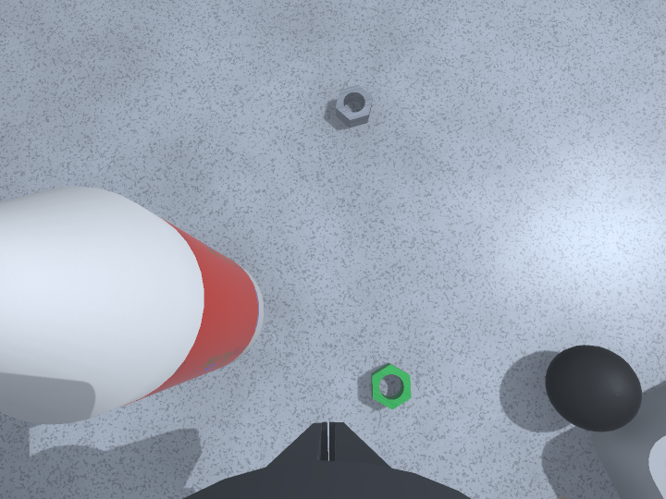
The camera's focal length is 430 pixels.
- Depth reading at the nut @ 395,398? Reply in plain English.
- The nut @ 395,398 has a depth from the camera of 8.6 inches.
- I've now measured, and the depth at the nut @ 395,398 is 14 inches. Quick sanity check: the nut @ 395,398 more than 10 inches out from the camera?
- yes
